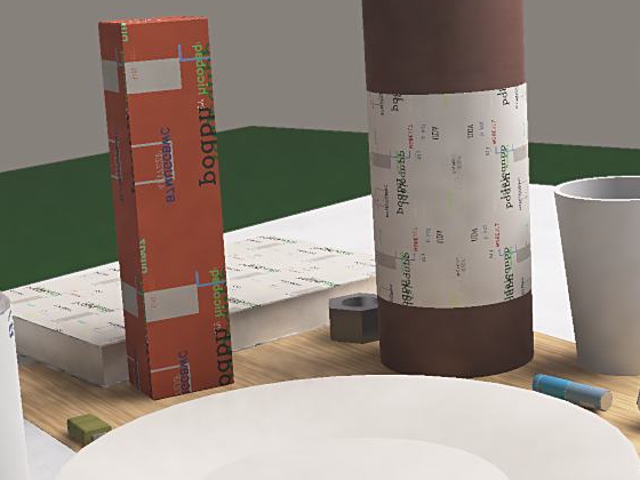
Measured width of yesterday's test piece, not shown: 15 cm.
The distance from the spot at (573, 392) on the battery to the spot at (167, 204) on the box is 23.1 cm.
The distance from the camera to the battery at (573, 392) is 69.2 cm.
